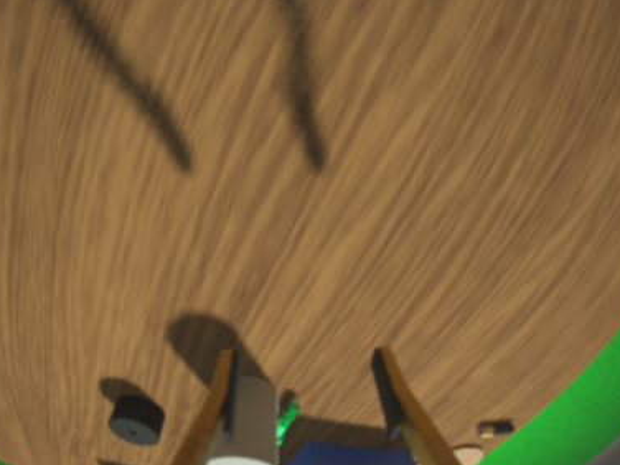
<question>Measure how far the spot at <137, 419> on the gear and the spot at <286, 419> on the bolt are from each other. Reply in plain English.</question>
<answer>approx 10.4 cm</answer>
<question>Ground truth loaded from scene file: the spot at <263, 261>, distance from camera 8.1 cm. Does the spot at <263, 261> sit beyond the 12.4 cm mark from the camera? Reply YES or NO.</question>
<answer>NO</answer>
